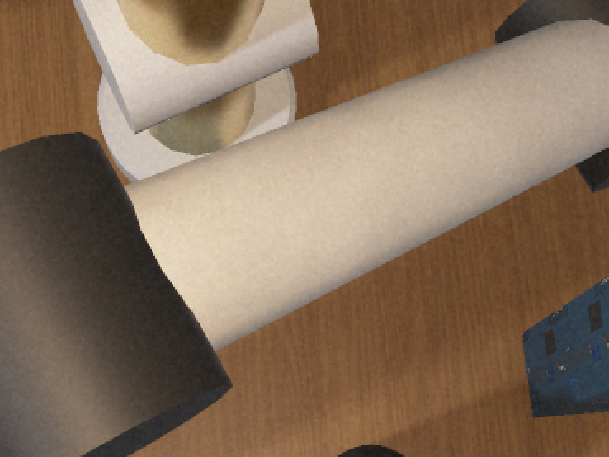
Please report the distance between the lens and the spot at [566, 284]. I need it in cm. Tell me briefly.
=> Roughly 91 cm.
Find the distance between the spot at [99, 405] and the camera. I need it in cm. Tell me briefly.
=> The depth is 35.1 cm.
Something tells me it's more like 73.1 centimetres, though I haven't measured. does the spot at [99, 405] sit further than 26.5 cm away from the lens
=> yes
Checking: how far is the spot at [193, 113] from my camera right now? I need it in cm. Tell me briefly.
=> Somewhere near 78.8 cm.
